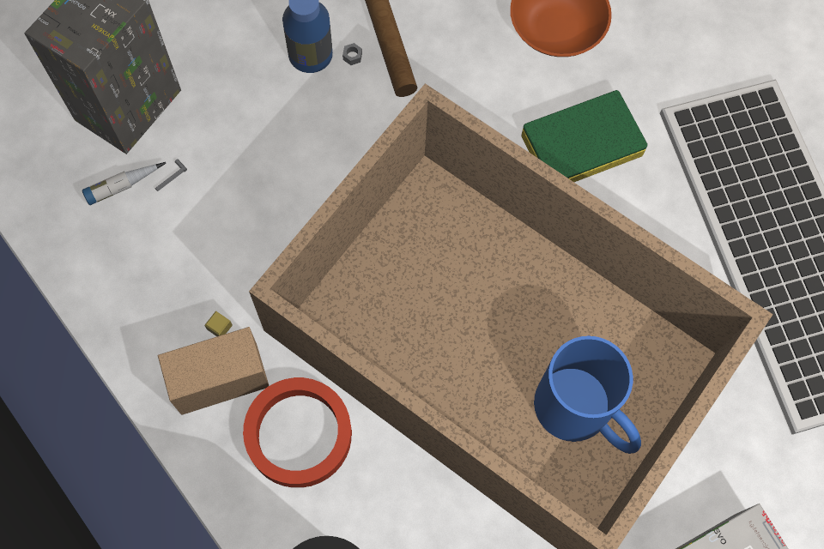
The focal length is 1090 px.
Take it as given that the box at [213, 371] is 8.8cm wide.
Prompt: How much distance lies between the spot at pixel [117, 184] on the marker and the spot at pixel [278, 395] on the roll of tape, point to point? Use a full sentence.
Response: A straight line from the spot at pixel [117, 184] on the marker to the spot at pixel [278, 395] on the roll of tape would be 27.7cm long.

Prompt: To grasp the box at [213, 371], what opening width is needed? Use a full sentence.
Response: Width-wise, the box at [213, 371] comes in at 8.8cm.

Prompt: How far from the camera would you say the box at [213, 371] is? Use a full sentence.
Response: The range from the camera to the box at [213, 371] is 99cm.

